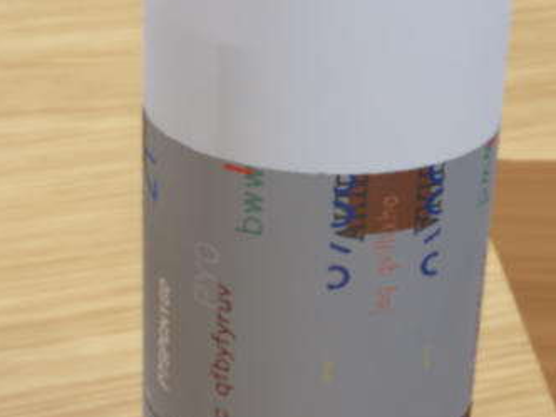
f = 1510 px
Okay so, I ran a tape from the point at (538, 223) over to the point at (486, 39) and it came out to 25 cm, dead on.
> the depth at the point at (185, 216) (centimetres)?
~23.7 cm.
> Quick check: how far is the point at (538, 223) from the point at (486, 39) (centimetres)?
25 cm.
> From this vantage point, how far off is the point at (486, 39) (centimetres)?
~22.8 cm.
